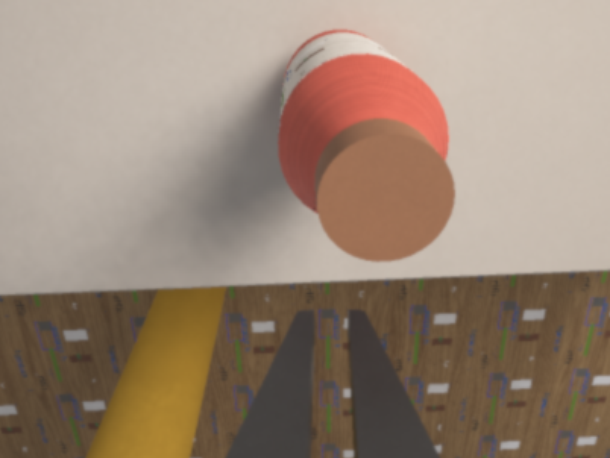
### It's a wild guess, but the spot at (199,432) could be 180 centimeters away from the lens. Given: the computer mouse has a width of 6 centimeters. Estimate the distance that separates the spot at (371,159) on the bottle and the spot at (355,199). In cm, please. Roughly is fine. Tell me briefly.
~1 centimeter

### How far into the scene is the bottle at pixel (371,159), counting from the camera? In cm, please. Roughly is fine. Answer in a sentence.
The bottle at pixel (371,159) sits about 11 centimeters away.

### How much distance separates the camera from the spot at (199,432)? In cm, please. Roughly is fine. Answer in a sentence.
I'd estimate 117 centimeters.

